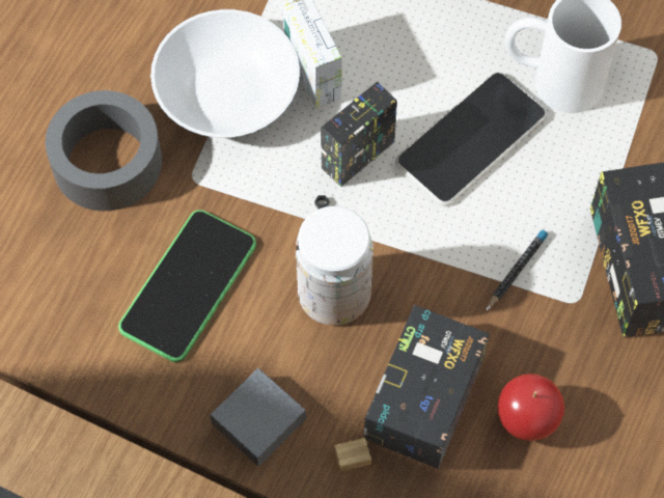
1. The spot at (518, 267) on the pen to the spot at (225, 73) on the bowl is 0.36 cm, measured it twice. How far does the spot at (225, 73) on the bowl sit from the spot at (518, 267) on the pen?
That 0.36 cm doesn't fit this picture. I'd estimate 0.36 m.
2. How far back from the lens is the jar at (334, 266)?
1.49 m.
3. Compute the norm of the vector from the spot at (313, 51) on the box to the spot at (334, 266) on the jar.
0.25 m.
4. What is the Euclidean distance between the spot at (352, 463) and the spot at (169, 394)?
0.18 m.
